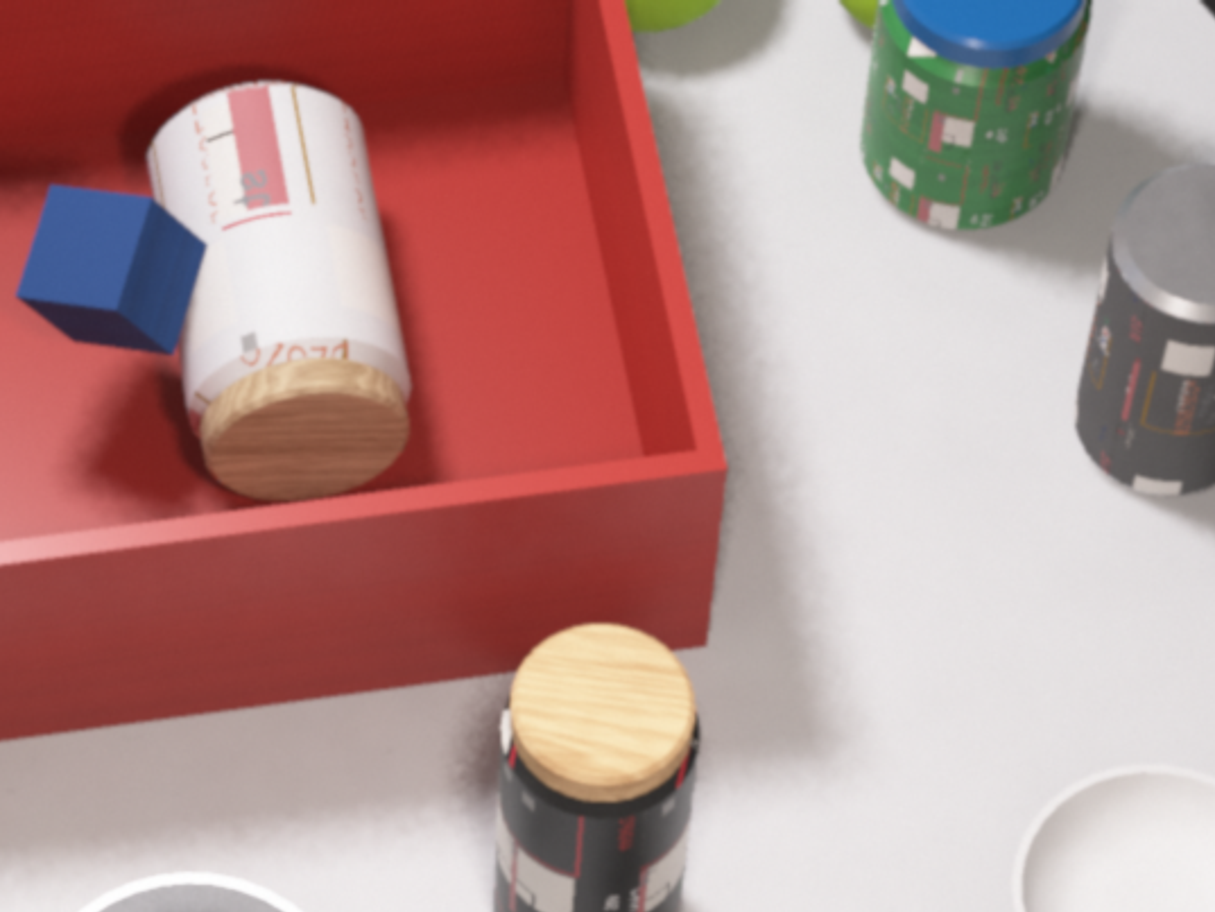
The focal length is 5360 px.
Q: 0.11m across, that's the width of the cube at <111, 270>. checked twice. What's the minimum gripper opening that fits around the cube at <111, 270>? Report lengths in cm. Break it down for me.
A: Real size ~ 11.0 cm (from the question)
No estimate is needed, so the answer is 11.0 cm.
